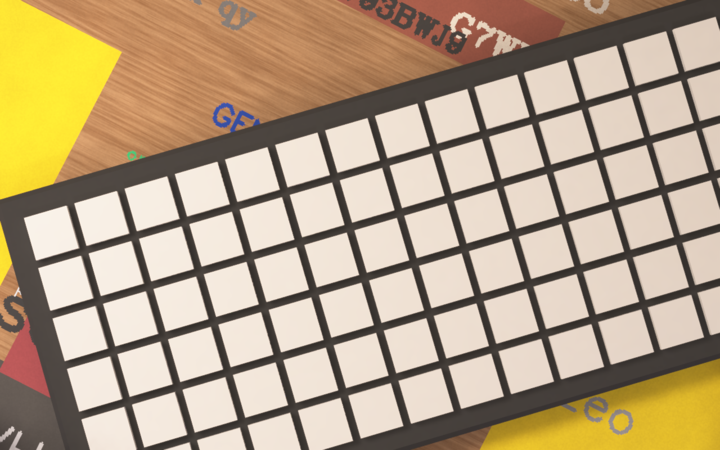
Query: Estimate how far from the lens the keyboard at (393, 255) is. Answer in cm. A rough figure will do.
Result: I'd estimate 62 cm.
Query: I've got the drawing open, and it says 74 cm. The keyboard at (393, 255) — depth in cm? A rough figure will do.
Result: 74 cm from the camera.
